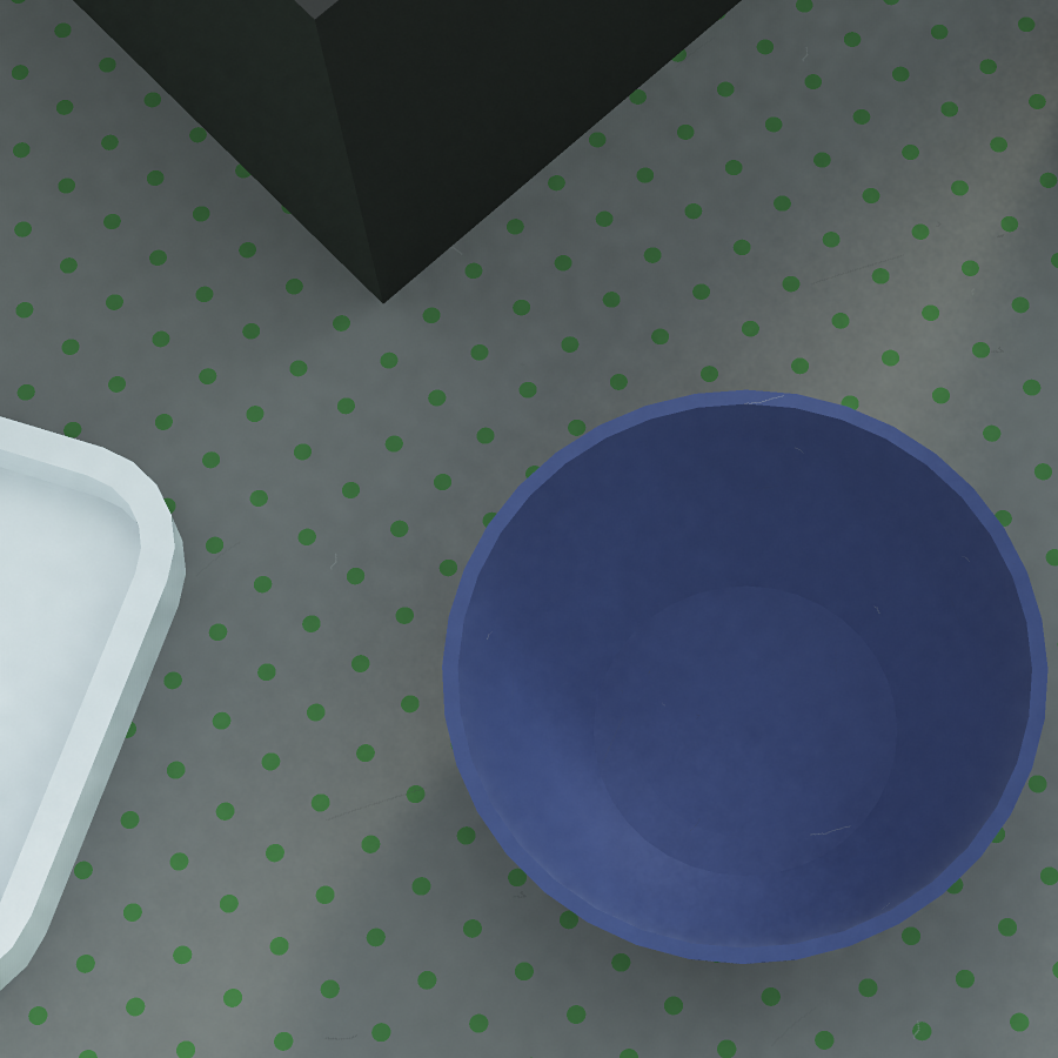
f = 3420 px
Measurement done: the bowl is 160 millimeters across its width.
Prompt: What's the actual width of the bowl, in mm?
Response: 160 millimeters

